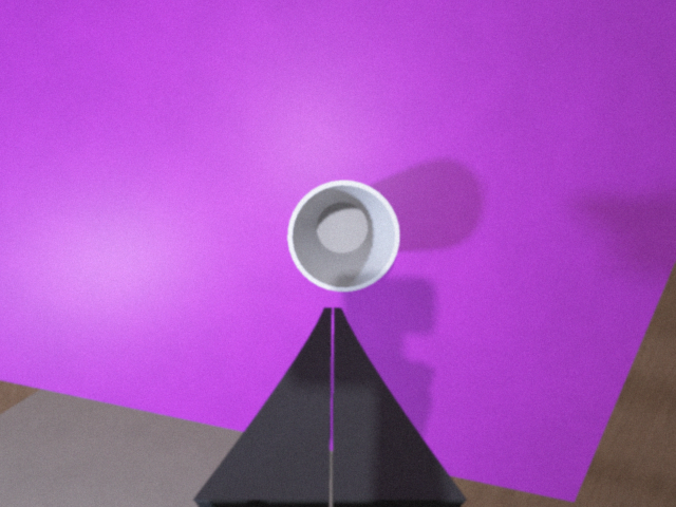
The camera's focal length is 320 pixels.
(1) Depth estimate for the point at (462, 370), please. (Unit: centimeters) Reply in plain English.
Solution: The distance from the camera to the point at (462, 370) is 33.5cm.
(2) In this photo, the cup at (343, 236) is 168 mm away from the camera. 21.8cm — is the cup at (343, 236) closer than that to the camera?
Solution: yep
